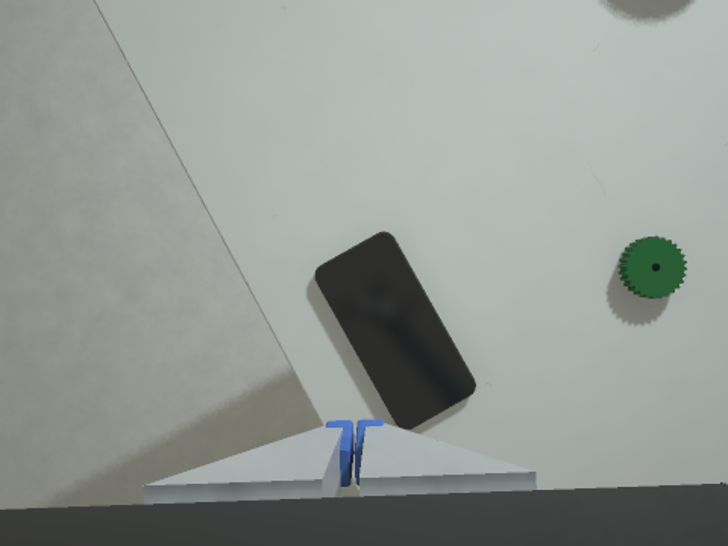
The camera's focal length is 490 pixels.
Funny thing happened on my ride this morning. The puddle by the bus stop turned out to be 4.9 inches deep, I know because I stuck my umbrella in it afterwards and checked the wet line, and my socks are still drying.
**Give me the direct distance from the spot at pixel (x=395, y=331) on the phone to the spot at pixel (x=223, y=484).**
13.6 inches

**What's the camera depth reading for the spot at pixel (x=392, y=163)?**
16.9 inches

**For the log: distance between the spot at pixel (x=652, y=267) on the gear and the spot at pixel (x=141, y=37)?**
19.3 inches

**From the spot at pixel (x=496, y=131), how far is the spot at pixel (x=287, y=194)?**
7.6 inches

